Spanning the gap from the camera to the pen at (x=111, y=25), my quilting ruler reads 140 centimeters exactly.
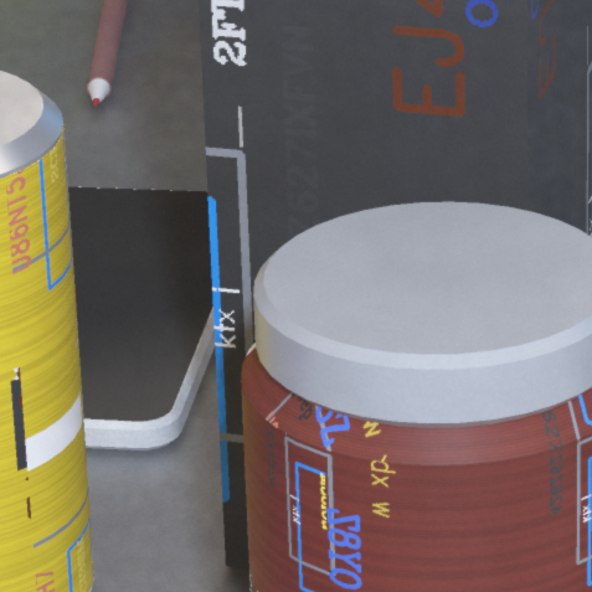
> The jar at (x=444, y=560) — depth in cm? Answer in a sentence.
It's 80.9 centimeters away.
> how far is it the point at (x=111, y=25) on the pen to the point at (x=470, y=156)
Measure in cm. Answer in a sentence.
It comes to 47.8 centimeters.
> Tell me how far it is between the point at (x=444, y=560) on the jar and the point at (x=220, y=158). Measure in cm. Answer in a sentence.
It comes to 19.5 centimeters.
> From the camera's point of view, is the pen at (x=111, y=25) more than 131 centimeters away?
Yes.
